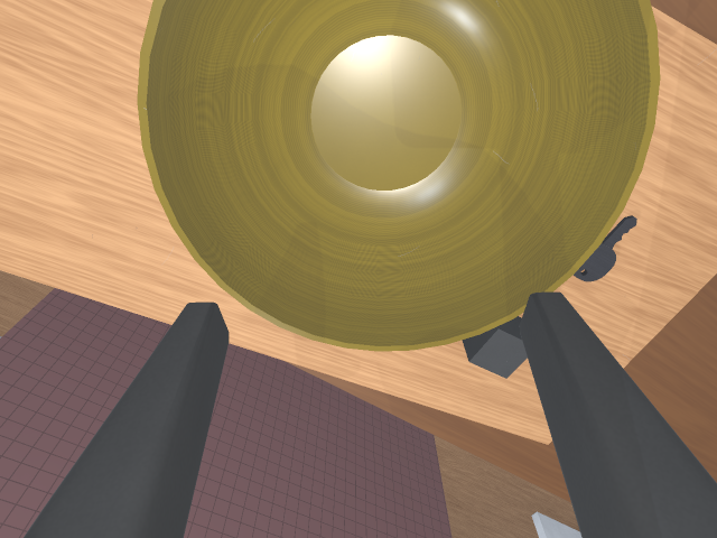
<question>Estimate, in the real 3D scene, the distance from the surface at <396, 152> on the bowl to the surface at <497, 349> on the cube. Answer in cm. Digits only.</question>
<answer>12.4</answer>
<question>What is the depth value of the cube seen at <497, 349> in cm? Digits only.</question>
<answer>25.5</answer>
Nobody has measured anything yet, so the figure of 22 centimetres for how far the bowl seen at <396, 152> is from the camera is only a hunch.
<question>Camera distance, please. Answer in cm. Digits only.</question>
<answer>22.2</answer>
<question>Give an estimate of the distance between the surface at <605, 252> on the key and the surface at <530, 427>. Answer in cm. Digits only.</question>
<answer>14.9</answer>
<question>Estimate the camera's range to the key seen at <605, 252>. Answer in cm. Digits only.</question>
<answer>25.1</answer>
